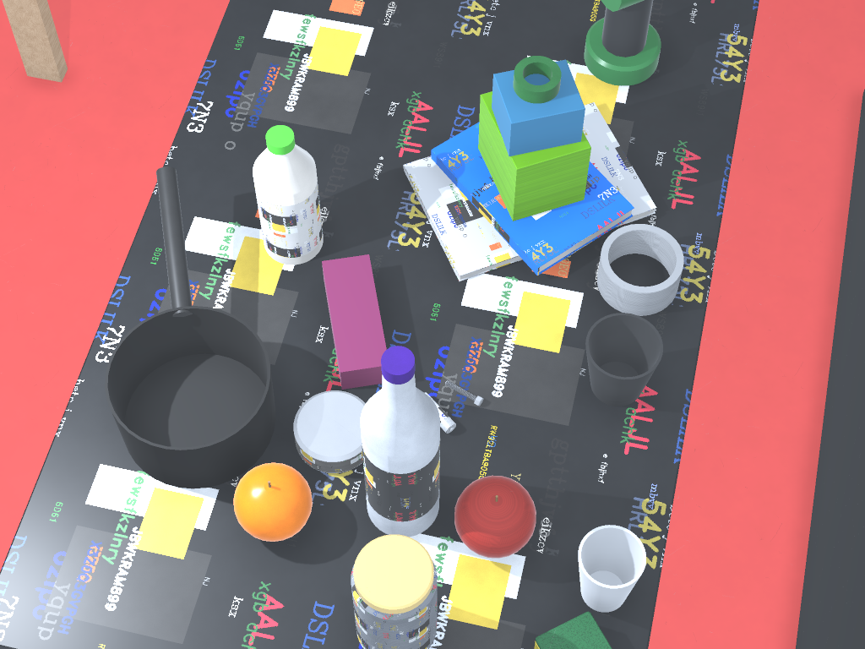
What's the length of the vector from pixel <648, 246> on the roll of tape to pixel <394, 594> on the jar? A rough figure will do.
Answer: Roughly 2 feet.
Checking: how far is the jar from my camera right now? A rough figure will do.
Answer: Roughly 5 feet from the viewpoint.
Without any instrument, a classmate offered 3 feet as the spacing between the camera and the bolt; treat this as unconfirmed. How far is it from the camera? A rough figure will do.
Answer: About 6 feet from the camera.
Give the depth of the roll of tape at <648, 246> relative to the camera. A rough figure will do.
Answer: About 6 feet from the camera.
